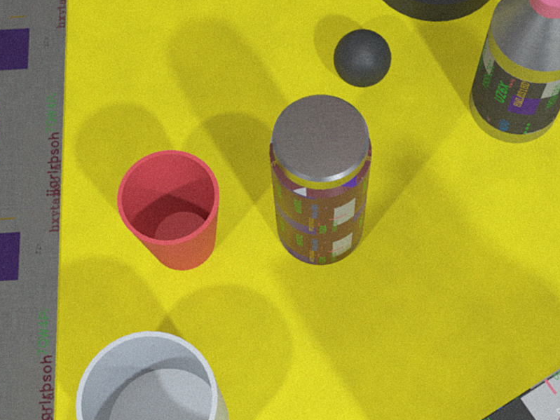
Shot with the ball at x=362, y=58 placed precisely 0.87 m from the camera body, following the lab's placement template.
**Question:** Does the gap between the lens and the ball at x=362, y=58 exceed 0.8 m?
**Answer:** Yes.

